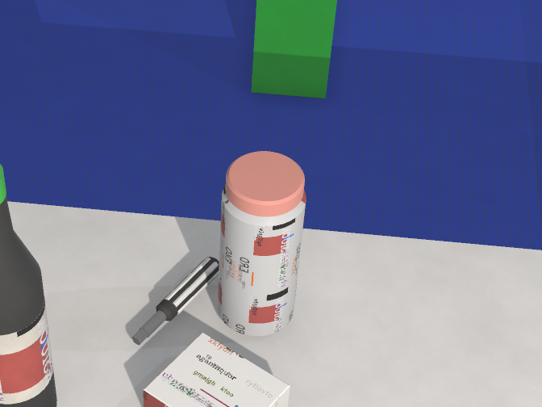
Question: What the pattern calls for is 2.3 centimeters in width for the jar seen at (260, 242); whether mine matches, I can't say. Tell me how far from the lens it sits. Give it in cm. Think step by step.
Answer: Physical size ≈ 5.8 cm
Edges: (220, 241), (300, 245)
Size in pixels = √((300 − 220)² + (245 − 241)²) = 80 px
Focal length ≈ 1220 px
Depth = focal length × physical size / size in pixels = 1220 × 5.8 / 80 = 88.5 cm
